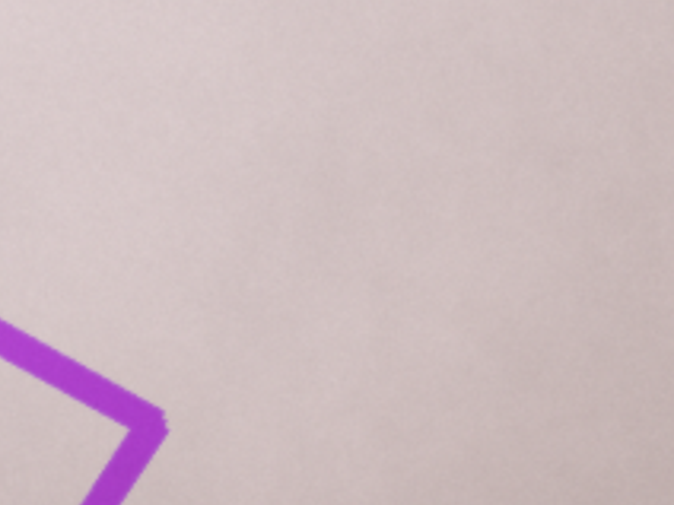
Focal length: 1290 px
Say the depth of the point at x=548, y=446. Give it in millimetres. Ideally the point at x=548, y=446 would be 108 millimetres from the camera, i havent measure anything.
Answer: about 144 millimetres
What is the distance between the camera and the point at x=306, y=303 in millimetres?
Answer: about 137 millimetres
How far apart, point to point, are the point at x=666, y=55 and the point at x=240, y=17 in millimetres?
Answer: about 43 millimetres
